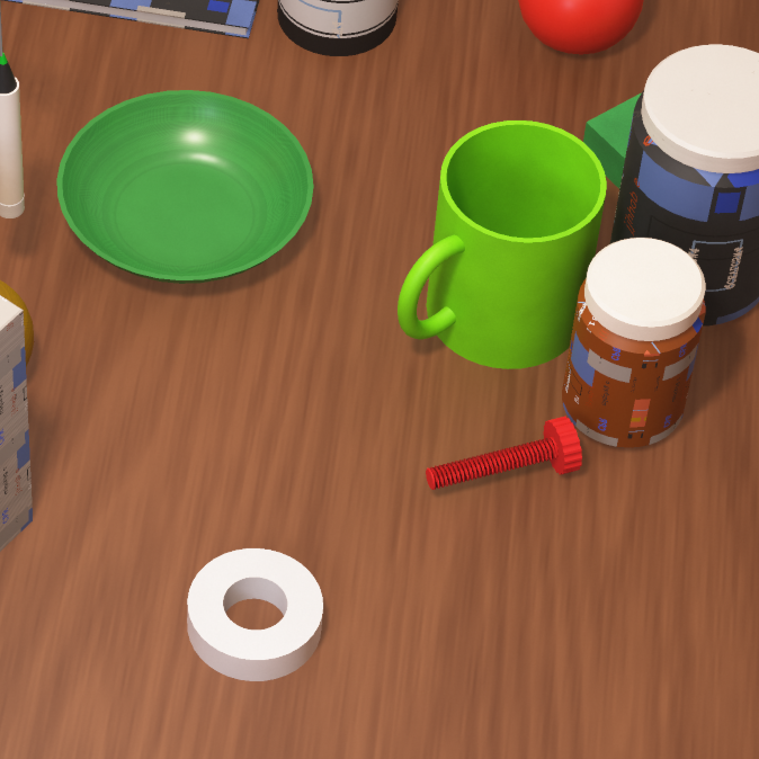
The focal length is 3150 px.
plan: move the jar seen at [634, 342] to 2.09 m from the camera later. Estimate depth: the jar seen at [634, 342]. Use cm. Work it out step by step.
True span ≈ 11.2 cm
Edges: (613, 445), (654, 239)
Span in pixels = √((654 − 613)² + (445 − 239)²) = 210 px
Distance from the camera = focal length × true span ÷ span in pixels = 3150 × 11.2 ÷ 210 = 168.0 cm
